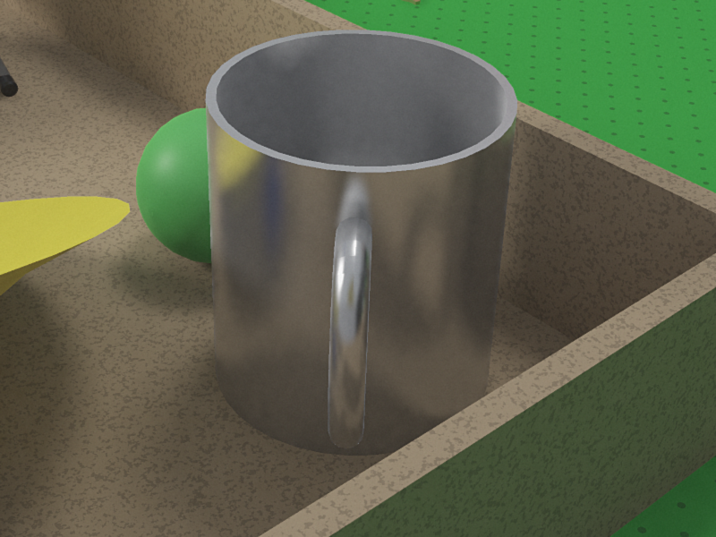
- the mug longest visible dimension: 135 millimetres.
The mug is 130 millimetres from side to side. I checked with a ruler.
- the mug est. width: 130 millimetres.
